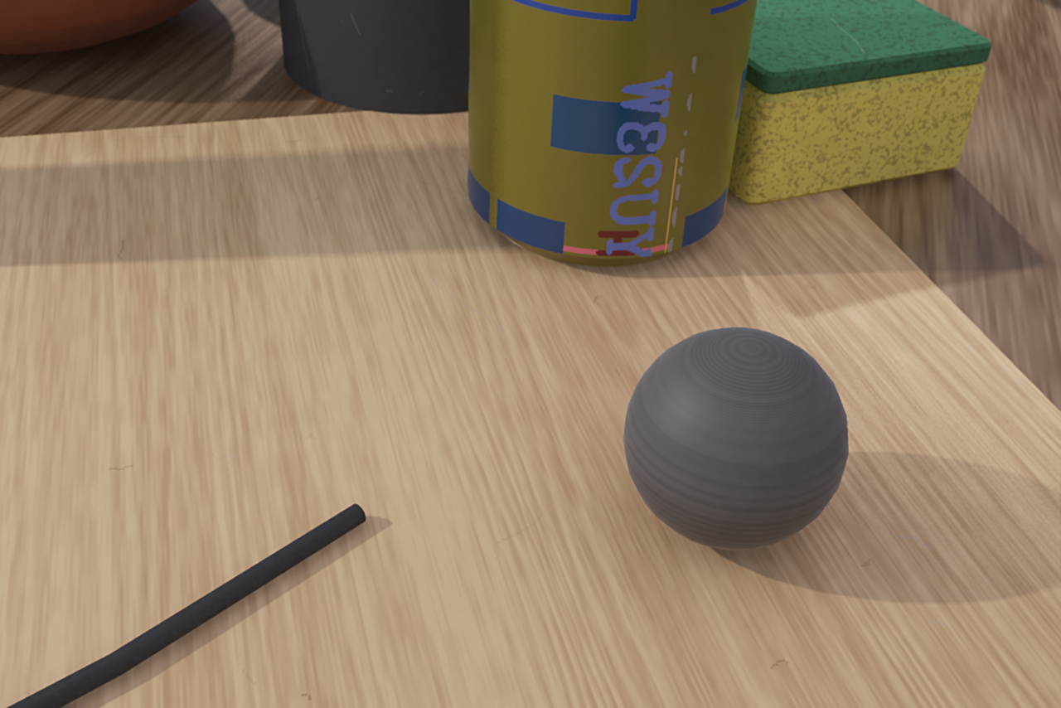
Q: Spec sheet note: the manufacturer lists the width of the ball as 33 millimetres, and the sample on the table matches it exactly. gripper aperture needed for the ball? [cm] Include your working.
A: True span = 3.3 cm (given)
Answer: 3.3 cm
